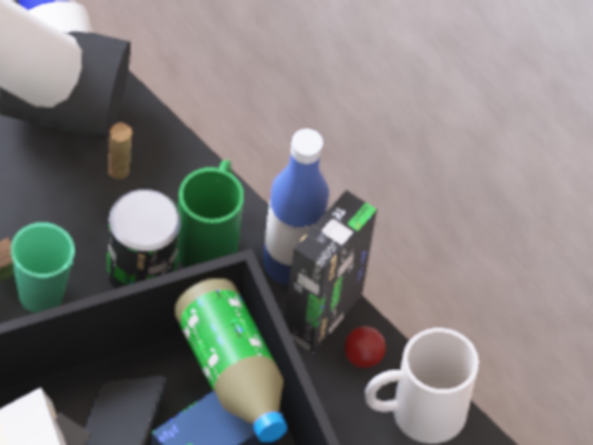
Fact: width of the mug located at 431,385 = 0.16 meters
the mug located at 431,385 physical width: 0.16 meters.
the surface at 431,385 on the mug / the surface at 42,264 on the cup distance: 0.57 meters.
